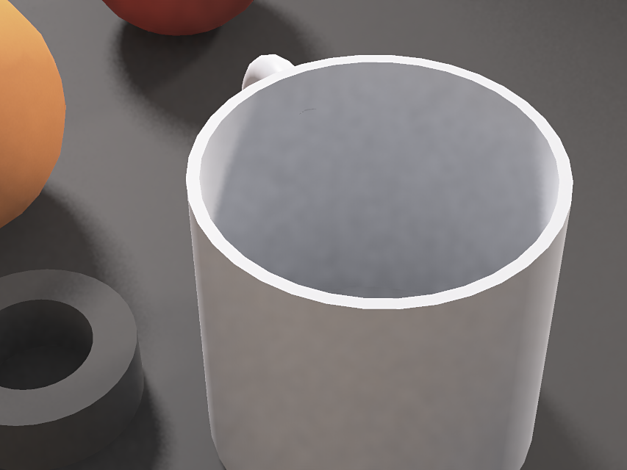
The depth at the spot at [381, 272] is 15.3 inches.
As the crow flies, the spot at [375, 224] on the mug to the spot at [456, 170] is 1.3 inches.
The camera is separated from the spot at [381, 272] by 15.3 inches.
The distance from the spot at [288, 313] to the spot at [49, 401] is 3.5 inches.
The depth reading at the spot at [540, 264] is 11.4 inches.
